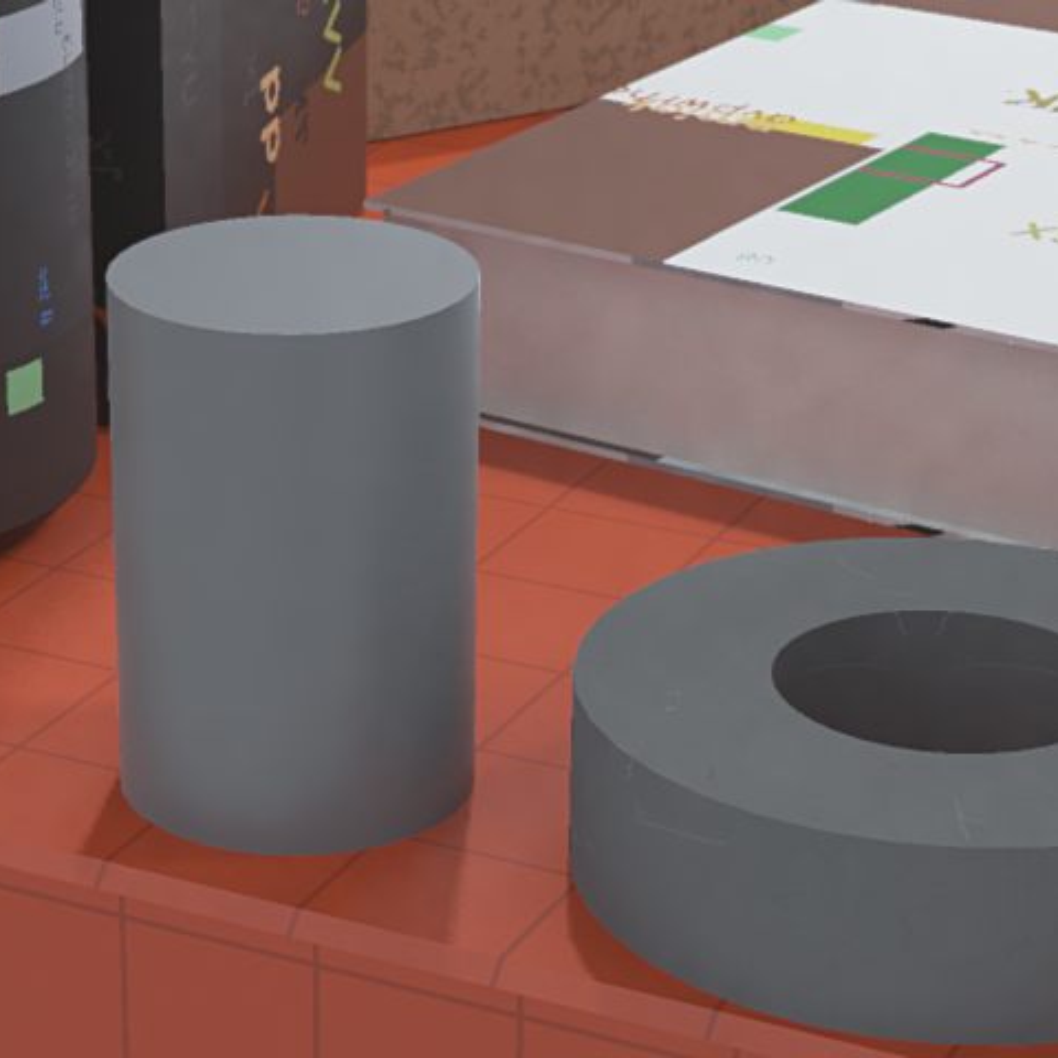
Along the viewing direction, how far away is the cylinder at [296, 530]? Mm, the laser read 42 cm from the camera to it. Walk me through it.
Depth = 42.0 cm (given)
No estimate is needed, so the answer is 42.0 cm.
